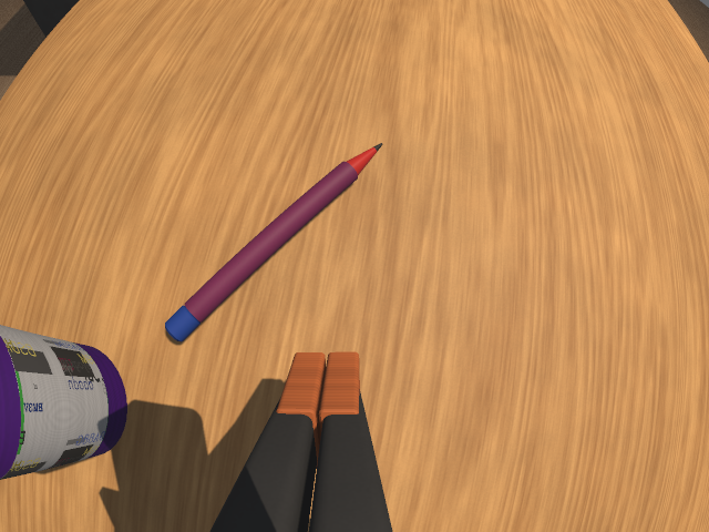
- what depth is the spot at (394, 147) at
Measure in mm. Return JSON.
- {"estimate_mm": 166}
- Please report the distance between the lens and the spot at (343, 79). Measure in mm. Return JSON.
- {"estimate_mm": 178}
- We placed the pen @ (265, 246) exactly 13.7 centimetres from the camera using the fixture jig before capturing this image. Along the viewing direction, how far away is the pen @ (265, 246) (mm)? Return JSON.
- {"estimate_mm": 137}
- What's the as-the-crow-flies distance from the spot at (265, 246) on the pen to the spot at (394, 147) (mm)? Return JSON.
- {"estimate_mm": 77}
